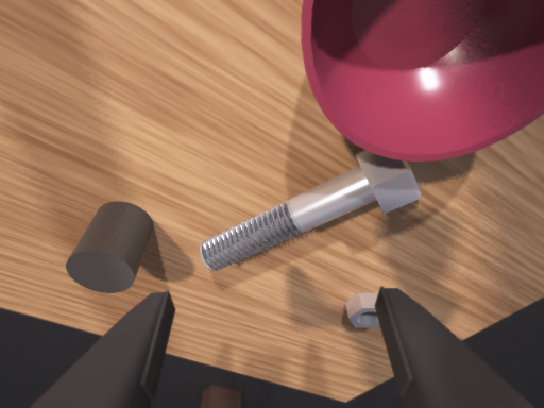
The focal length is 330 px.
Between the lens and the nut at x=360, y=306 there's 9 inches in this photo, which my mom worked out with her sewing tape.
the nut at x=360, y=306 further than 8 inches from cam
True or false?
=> true
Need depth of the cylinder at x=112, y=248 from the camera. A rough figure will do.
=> approx. 6 inches
